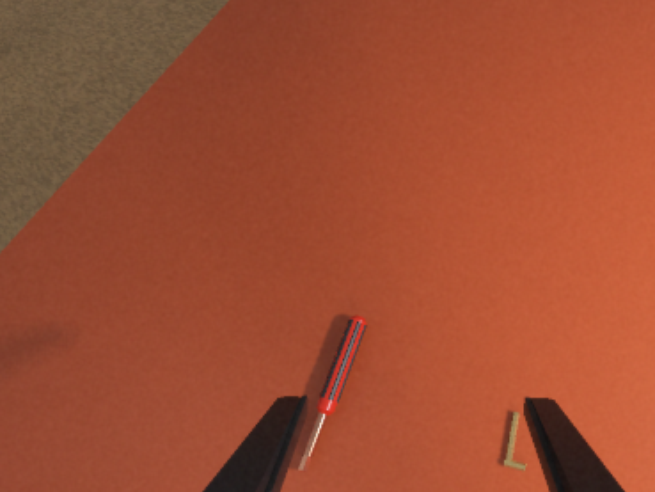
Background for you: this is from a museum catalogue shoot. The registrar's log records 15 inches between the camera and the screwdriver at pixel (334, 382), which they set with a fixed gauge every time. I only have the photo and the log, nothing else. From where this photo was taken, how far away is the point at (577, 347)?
13 inches

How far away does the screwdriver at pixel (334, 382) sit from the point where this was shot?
15 inches

